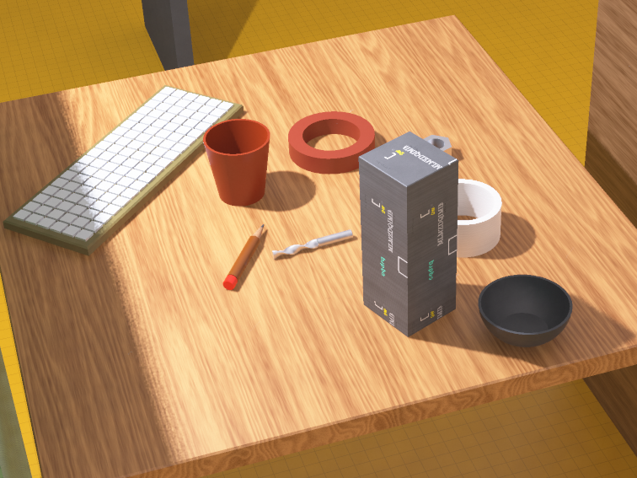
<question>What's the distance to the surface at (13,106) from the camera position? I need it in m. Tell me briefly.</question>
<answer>Its depth is about 1.94m.</answer>
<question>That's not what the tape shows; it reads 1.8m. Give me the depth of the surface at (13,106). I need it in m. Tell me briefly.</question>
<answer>That's 1.8m.</answer>
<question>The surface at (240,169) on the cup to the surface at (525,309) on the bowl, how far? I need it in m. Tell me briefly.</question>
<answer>Straight line: 0.36m.</answer>
